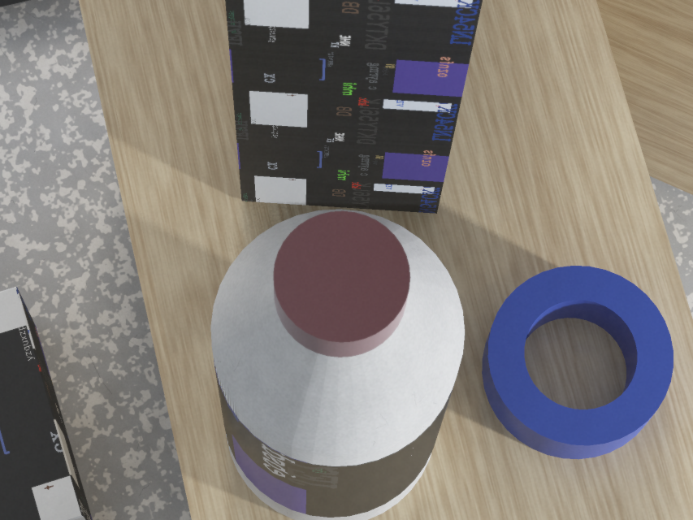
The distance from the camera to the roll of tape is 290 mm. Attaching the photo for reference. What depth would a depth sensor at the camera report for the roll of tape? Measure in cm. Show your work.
Depth = 29.0 cm (your figure)
No estimate is needed, so the answer is 29.0 cm.
